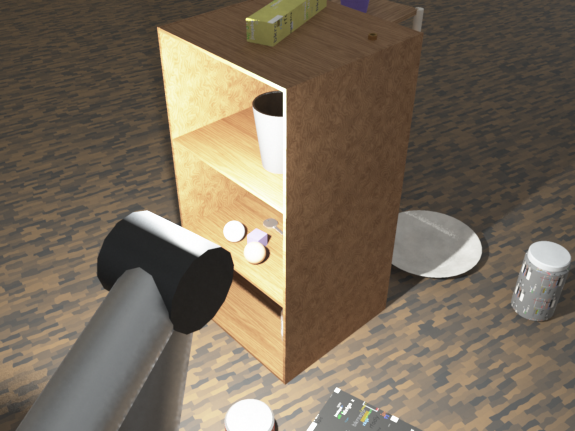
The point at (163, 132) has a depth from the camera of 191.2 cm.
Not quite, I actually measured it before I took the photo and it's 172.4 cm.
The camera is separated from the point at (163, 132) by 172.4 cm.
